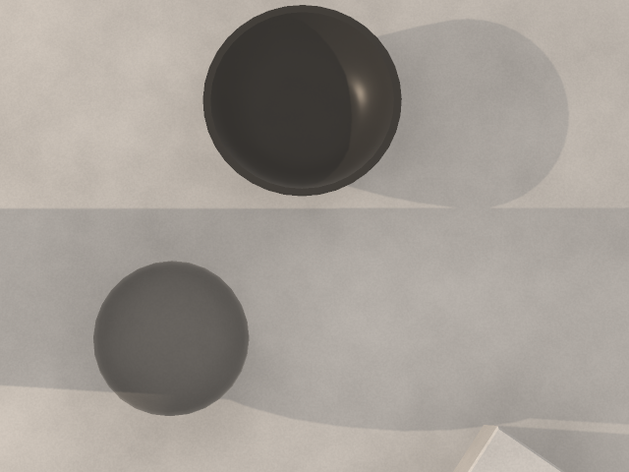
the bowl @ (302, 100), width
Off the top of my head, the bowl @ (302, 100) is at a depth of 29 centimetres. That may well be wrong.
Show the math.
Depth ≈ 39.0 cm
Endpoints: (233, 168), (370, 31)
Size in the image = √((370 - 233)² + (168 - 31)²) = 194 px
Focal length ≈ 1000 px
True size = depth · size in the image / focal length = 39.0 · 194 / 1000 = 7.6 cm
